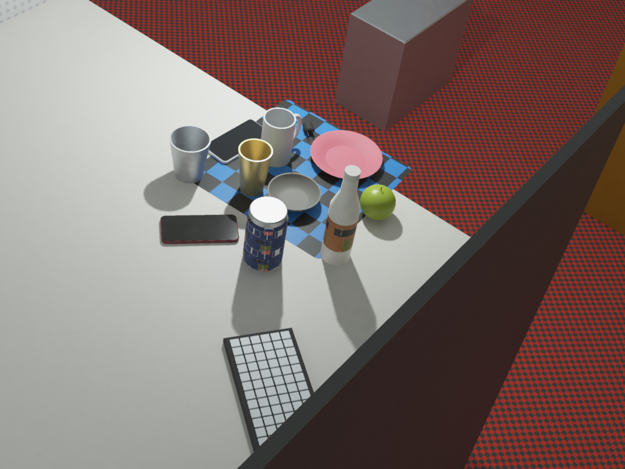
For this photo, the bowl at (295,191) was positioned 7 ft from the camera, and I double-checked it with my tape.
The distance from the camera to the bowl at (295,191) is 7 ft.
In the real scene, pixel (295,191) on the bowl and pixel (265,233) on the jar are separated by 1 ft, point to point.
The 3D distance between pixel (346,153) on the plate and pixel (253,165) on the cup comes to 1 ft.
